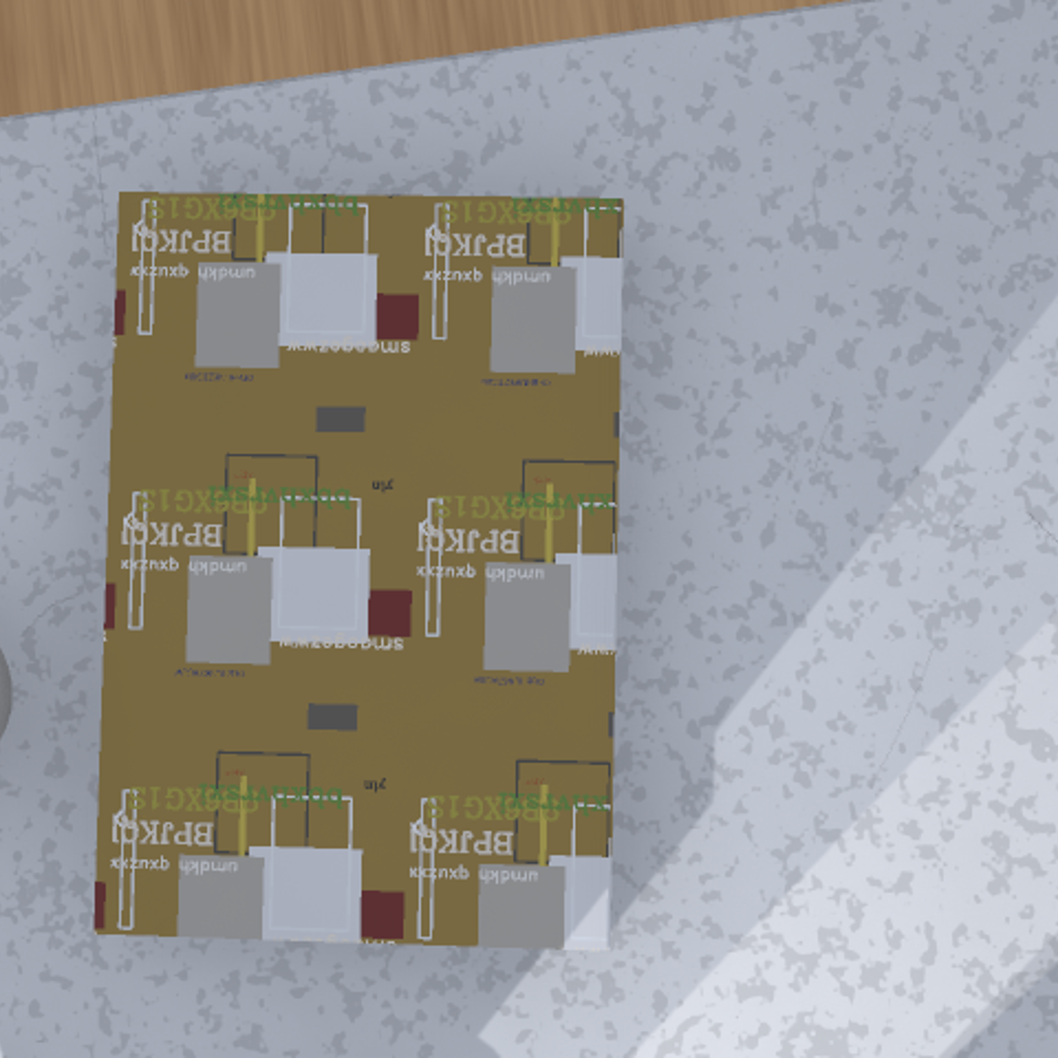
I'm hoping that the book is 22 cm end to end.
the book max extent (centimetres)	21.6
